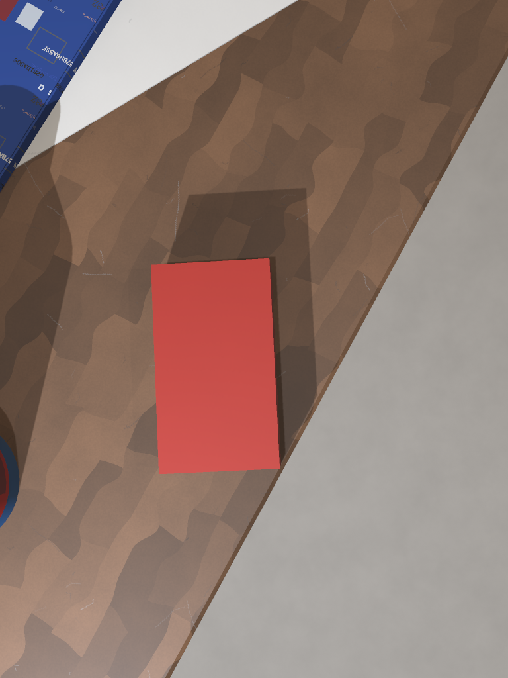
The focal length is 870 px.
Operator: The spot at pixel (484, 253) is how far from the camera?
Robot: 52.5 in
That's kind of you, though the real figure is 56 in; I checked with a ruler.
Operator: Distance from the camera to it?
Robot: 56 in
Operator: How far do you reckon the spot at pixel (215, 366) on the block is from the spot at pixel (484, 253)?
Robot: 43.5 in
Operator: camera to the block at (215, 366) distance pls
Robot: 15.9 in
